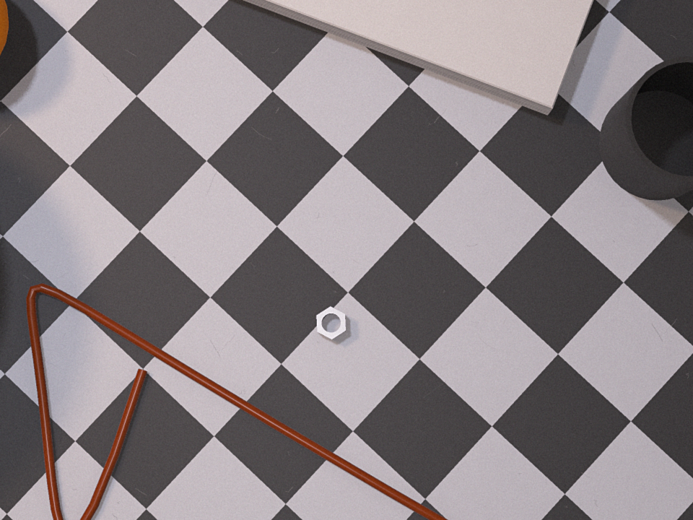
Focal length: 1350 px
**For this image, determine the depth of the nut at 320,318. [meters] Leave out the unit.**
0.758

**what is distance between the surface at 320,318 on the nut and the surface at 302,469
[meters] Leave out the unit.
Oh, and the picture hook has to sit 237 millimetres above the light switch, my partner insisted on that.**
0.085

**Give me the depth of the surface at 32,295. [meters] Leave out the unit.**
0.764

